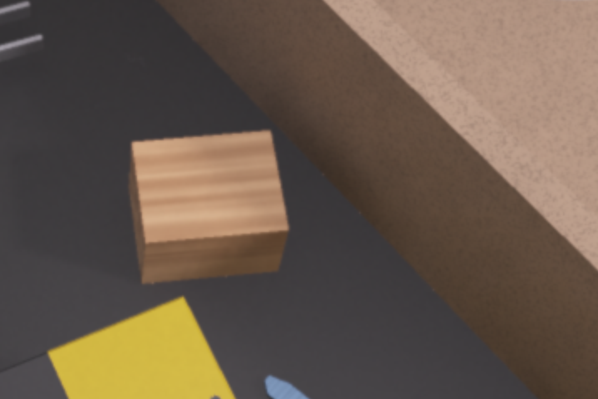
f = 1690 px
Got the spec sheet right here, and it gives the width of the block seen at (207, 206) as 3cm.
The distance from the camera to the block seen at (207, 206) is 34cm.
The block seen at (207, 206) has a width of 3cm.
